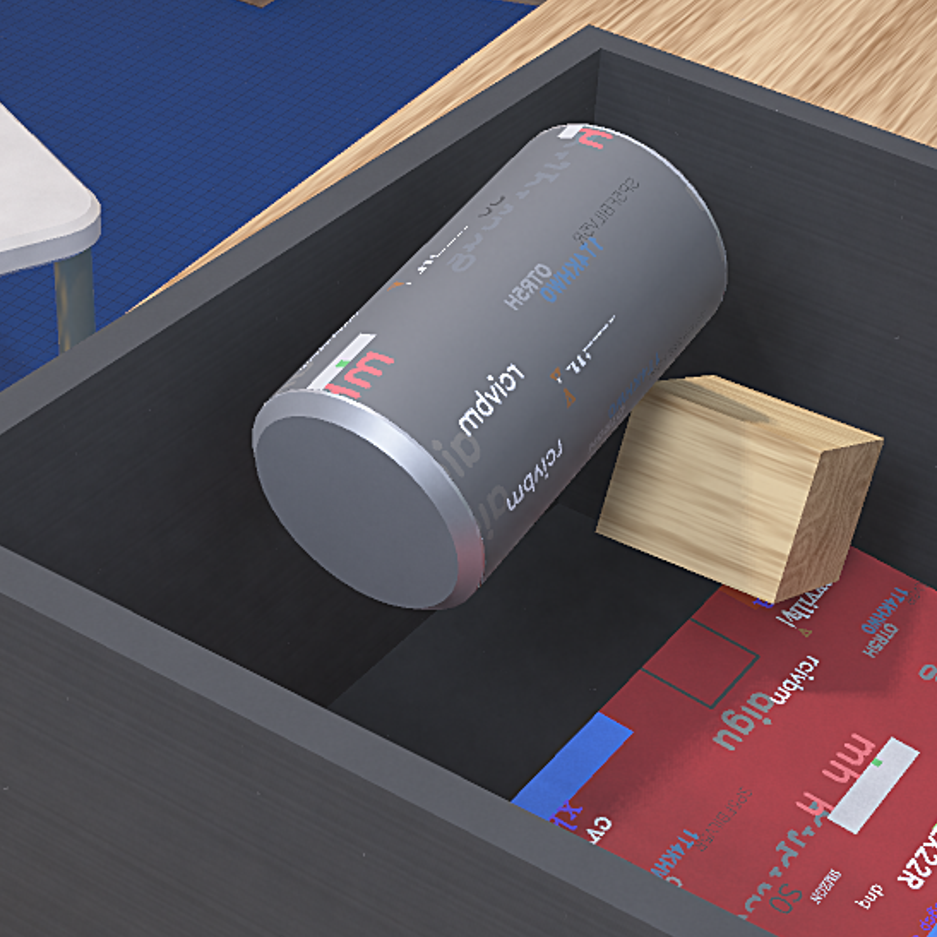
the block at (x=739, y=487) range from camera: 61.3 centimeters
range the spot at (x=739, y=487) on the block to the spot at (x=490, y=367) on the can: 9.3 centimeters
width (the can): 6.4 centimeters
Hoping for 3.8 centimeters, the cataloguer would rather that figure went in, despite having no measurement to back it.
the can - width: 6.4 centimeters
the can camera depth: 54.7 centimeters
